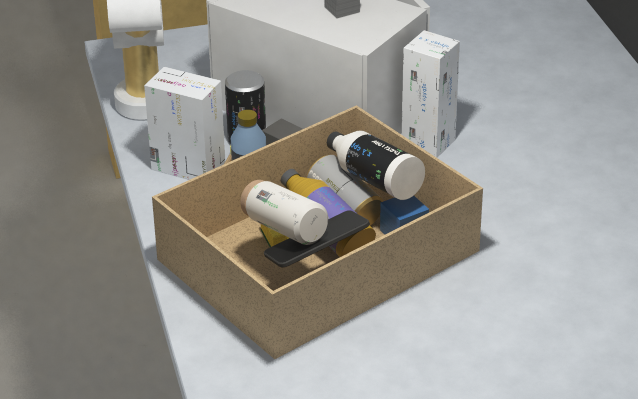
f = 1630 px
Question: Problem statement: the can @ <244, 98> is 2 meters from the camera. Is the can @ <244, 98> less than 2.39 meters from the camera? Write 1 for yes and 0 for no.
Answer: 1

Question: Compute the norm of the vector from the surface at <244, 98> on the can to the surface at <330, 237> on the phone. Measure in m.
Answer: 0.3

